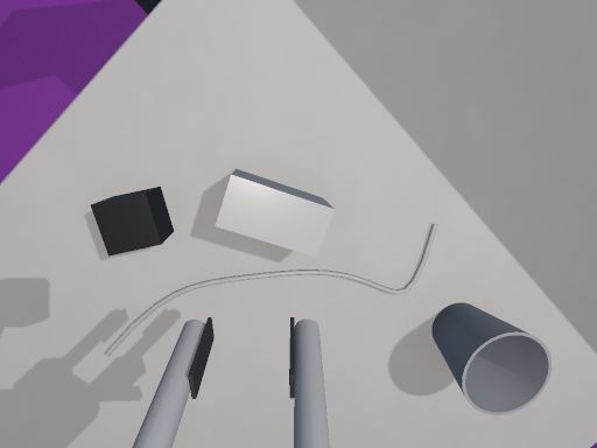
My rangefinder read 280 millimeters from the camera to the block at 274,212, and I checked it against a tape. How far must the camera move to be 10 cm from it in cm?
18 cm
